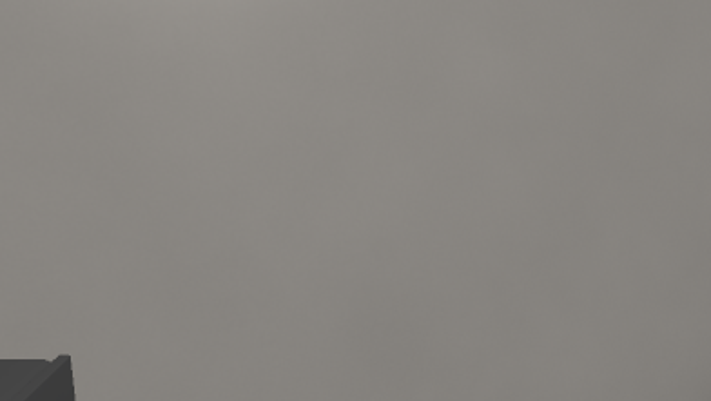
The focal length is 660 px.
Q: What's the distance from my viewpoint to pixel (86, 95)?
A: about 0.132 metres
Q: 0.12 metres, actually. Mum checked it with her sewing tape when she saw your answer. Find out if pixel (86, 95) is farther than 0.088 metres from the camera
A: yes
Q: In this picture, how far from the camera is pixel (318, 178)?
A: about 0.13 metres
